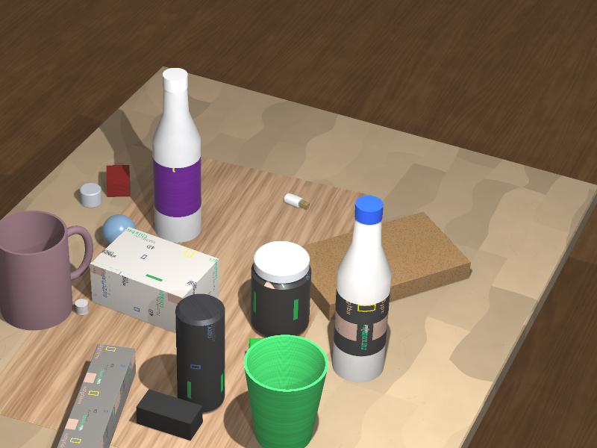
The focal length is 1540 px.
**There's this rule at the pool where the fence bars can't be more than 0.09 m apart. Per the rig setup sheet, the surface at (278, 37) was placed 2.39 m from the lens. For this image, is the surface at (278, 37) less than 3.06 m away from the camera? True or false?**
true

